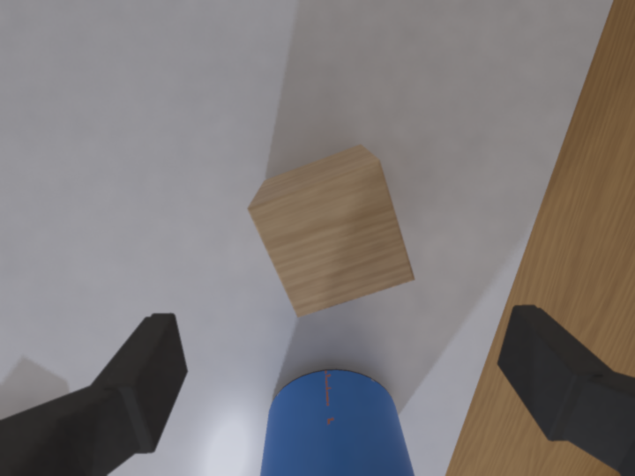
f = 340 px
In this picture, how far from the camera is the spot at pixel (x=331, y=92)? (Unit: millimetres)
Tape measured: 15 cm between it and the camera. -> 150 mm
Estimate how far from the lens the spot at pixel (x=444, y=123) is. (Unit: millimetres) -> 156 mm
